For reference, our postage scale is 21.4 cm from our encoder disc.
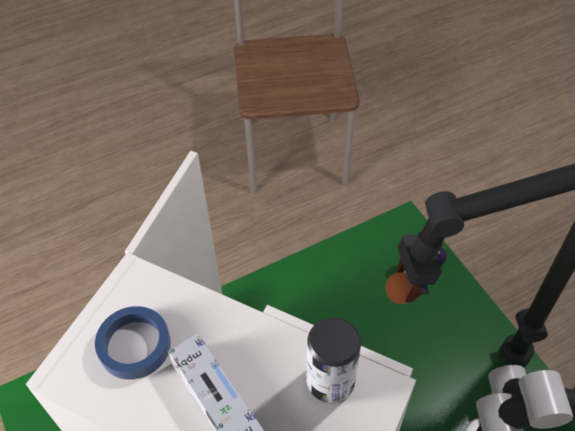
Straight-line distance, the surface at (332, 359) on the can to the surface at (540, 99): 265.5 cm.
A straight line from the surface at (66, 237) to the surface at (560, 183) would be 204.5 cm long.
